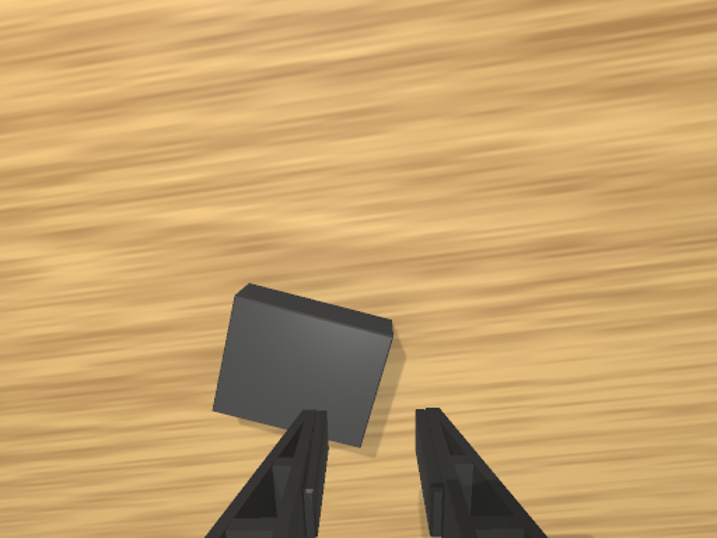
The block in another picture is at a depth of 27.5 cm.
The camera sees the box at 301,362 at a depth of 19.7 cm.
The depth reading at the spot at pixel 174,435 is 23.7 cm.
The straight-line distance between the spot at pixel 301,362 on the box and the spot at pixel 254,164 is 10 cm.
